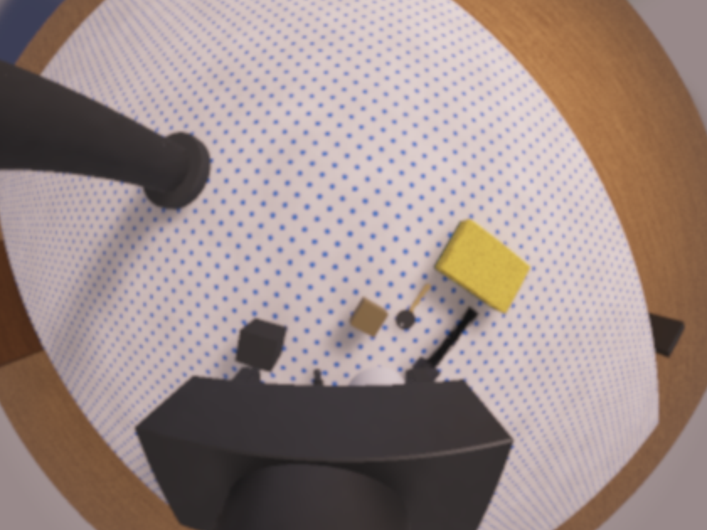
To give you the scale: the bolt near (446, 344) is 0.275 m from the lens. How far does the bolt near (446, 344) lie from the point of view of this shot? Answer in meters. 0.275 m.
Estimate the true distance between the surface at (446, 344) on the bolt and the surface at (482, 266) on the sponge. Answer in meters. Approx. 0.086 m.
